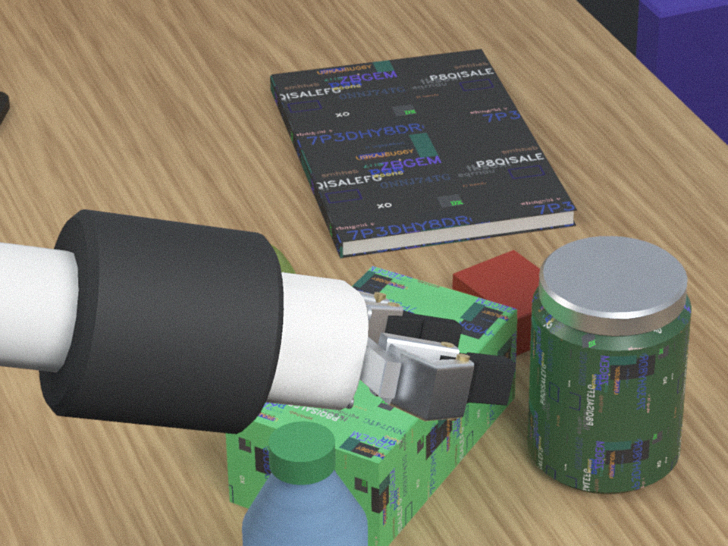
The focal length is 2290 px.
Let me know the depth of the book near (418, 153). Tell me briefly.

Estimated at 60.2 inches.

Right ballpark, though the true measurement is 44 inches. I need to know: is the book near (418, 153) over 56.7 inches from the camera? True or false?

false

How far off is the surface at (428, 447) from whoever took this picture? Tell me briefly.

35.2 inches.

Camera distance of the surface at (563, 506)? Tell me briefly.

The depth is 35.6 inches.

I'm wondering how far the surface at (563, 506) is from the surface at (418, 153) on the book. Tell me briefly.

Straight line: 10.5 inches.

